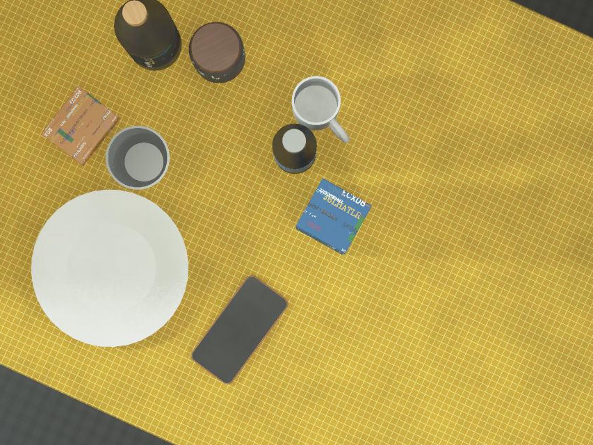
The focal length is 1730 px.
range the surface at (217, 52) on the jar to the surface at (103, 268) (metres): 0.35
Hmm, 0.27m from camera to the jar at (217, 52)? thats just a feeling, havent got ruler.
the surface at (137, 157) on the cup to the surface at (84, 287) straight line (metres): 0.2
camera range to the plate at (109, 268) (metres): 2.44
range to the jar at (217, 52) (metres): 2.34
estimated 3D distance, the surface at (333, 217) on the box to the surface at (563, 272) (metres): 0.38
